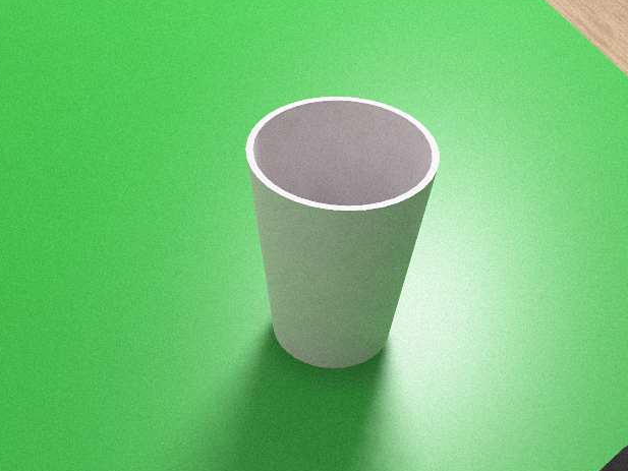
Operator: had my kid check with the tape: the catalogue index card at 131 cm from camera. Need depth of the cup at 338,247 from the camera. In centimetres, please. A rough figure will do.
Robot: 41
